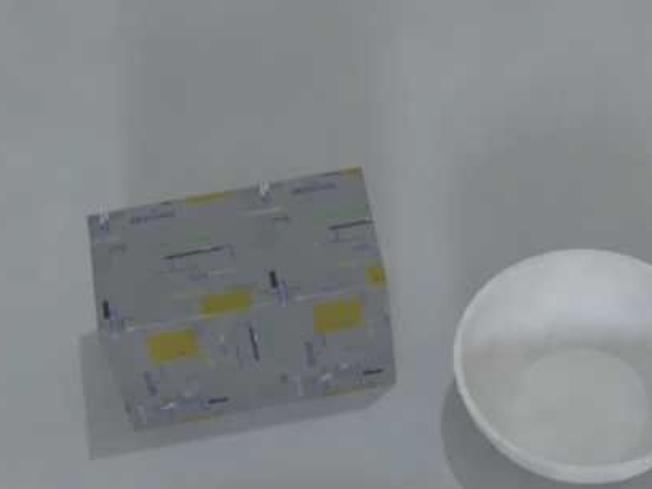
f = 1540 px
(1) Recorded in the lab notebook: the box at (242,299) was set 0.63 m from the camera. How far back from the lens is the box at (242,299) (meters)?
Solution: 0.63 m
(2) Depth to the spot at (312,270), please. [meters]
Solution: about 0.636 m
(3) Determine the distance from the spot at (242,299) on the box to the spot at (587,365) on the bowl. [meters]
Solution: about 0.164 m
